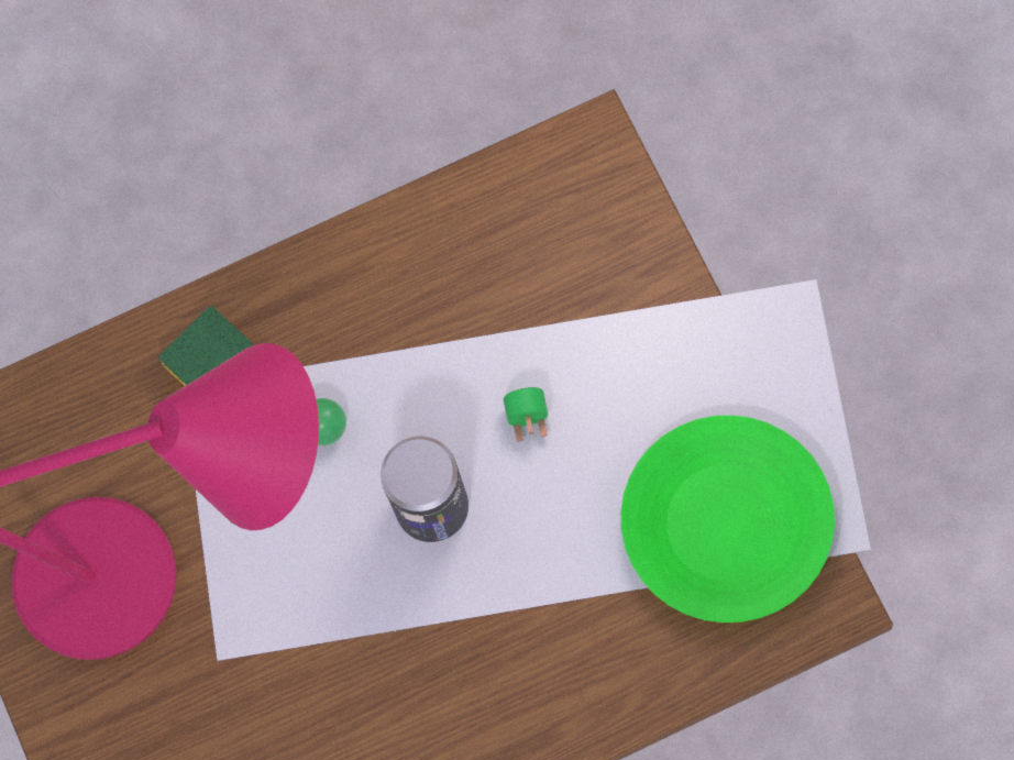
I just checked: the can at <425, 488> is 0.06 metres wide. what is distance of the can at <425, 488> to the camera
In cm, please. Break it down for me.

Real size ≈ 6.0 cm, as given
Edges: (389, 501), (460, 477)
Apparent size = √((460 − 389)² + (501 − 477)²) = 75 px
Focal length ≈ 2610 px
Depth = focal length × real size ÷ apparent size = 2610 × 6.0 ÷ 75 = 208.8 cm
